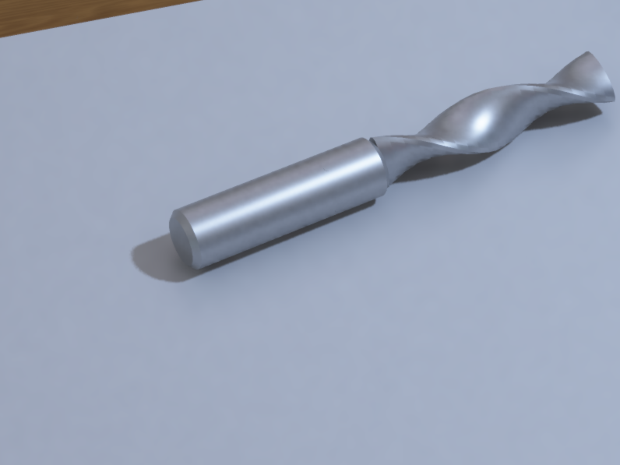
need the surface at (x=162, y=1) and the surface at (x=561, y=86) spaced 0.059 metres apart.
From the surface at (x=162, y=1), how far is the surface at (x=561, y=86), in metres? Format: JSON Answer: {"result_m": 1.438}
